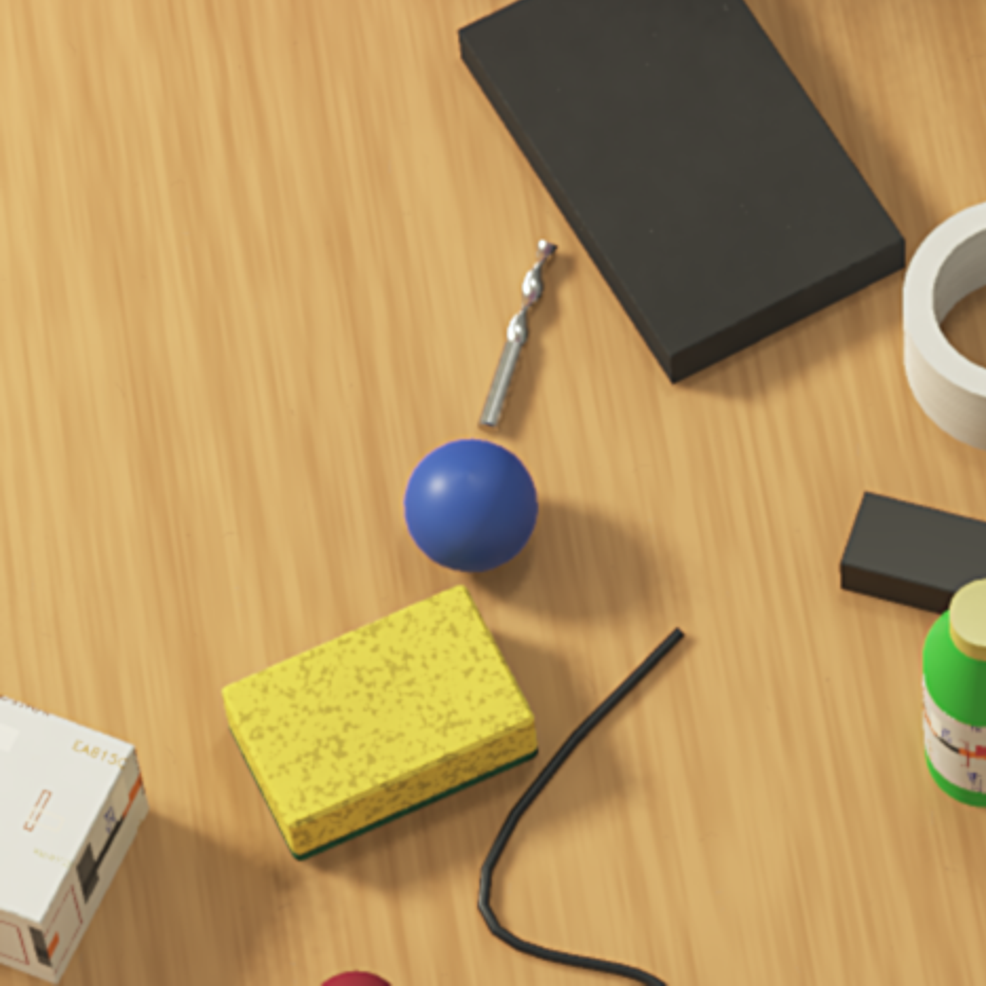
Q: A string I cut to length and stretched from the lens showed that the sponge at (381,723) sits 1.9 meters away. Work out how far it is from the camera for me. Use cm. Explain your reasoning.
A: Depth = 190.0 cm, as given
So the depth is 190.0 cm.
